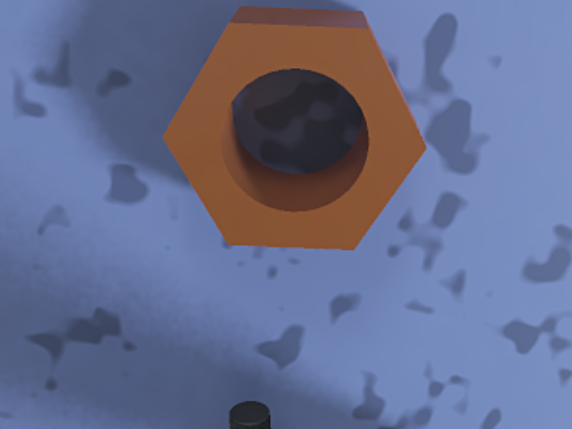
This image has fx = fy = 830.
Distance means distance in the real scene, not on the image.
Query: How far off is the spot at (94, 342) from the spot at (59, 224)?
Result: approx. 1.8 centimeters
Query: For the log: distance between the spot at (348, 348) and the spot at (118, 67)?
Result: approx. 5 centimeters
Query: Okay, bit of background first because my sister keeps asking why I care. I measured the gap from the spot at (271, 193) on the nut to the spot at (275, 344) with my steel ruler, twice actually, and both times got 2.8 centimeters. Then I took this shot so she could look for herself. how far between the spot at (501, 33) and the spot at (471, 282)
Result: approx. 3.4 centimeters
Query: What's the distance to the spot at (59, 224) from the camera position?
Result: approx. 11.4 centimeters
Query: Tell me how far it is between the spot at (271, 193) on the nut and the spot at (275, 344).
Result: 2.8 centimeters
